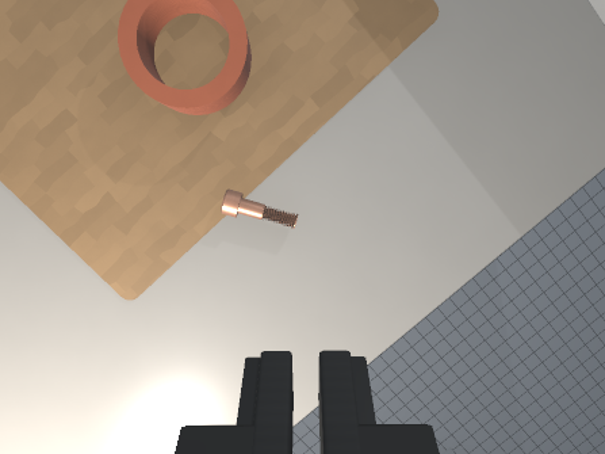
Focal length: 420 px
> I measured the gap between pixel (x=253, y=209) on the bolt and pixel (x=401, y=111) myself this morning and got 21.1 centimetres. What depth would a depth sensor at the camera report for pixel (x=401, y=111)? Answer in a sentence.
The camera sees pixel (x=401, y=111) at a depth of 50.4 centimetres.
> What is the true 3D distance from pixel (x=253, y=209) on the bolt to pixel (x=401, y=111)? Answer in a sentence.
Going straight from pixel (x=253, y=209) on the bolt to pixel (x=401, y=111) covers 21.1 centimetres.
